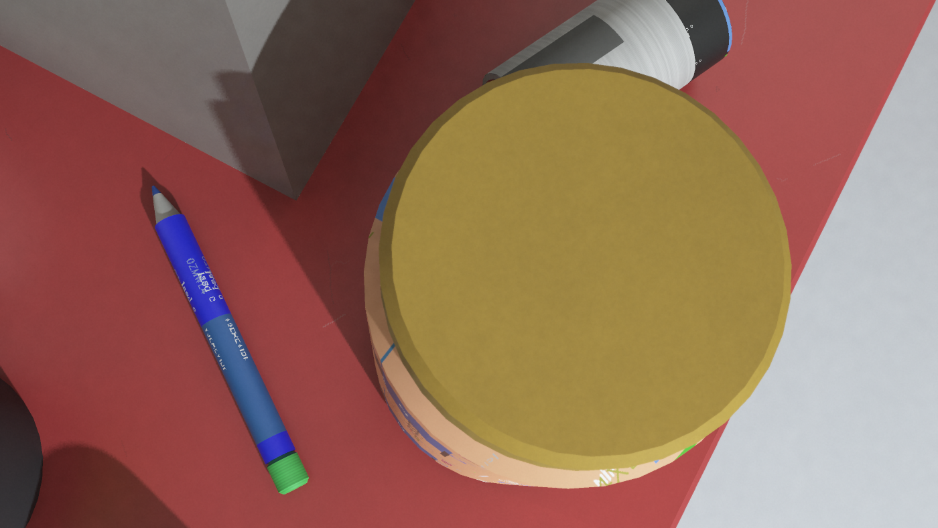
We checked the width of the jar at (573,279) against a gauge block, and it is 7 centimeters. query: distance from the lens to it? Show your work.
True size ≈ 7.0 cm (from the question)
Opposite edges: (364, 275), (790, 275)
Size in the image = 790 − 364 = 426 px
Focal length ≈ 940 px
Depth = focal length × true size ÷ size in the image = 940 × 7.0 ÷ 426 = 15.4 cm
